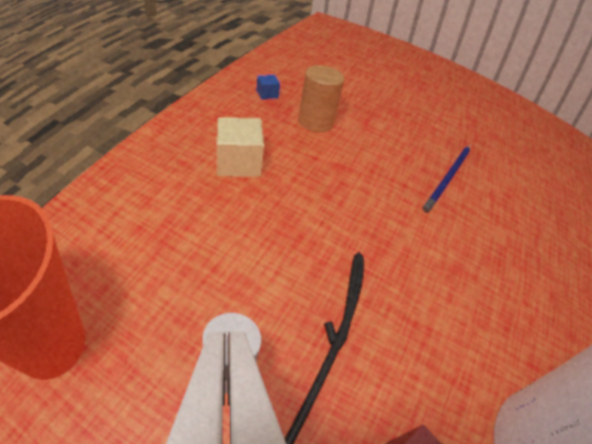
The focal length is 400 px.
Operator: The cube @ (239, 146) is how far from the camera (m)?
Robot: The cube @ (239, 146) sits about 0.324 meters away.
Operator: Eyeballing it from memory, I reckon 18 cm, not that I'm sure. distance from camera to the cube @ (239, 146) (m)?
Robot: I'd estimate 0.324 meters.
